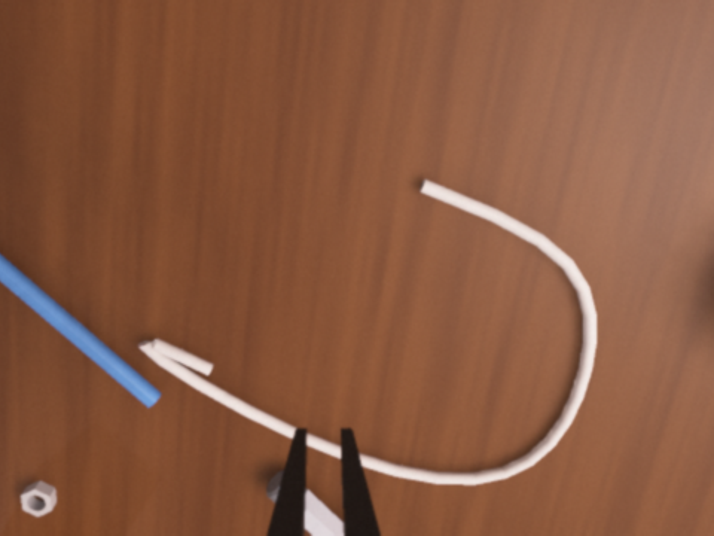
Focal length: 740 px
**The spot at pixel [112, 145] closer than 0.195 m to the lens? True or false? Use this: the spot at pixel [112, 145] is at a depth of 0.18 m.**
true

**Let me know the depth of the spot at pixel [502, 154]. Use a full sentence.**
The distance from the camera to the spot at pixel [502, 154] is 0.184 m.

